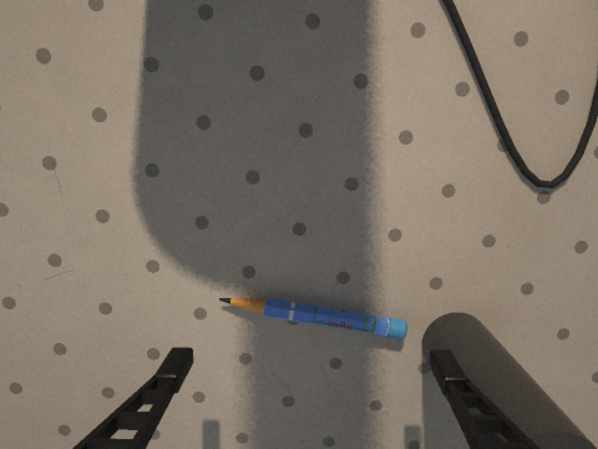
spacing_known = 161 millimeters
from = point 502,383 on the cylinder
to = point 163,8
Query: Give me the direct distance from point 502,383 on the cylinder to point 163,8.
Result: 161 millimeters
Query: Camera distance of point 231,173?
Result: 161 millimeters
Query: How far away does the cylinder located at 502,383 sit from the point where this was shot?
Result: 123 millimeters
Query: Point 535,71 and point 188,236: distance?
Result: 140 millimeters
